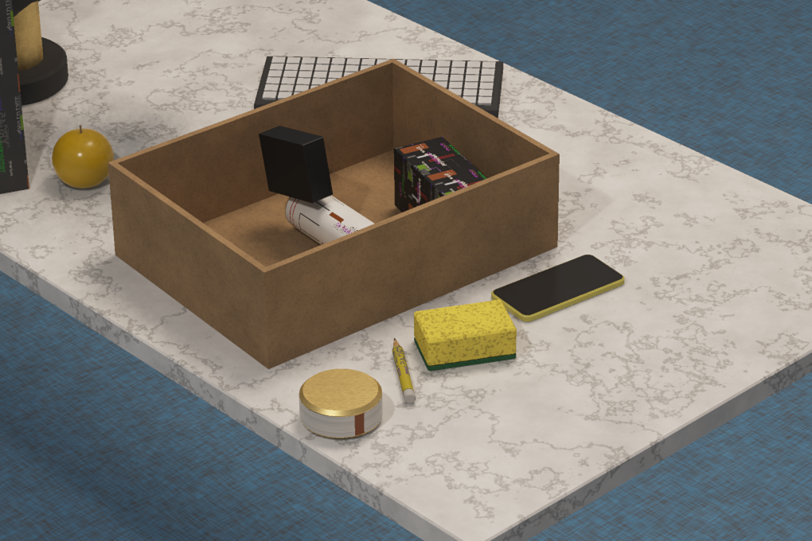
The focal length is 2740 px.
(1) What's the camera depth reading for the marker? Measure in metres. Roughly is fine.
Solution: 2.9 meters
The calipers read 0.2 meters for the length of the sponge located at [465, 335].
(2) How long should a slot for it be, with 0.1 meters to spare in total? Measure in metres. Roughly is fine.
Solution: 0.3 meters
